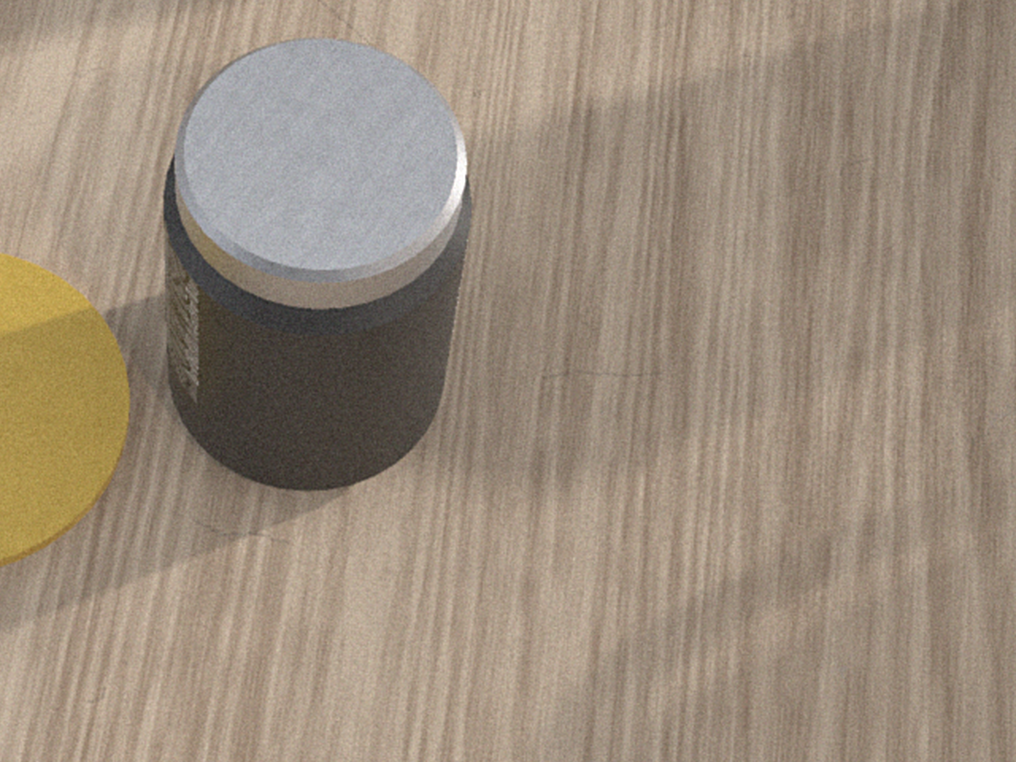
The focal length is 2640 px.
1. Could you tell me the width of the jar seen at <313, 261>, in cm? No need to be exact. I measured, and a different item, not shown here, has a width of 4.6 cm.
6 cm.
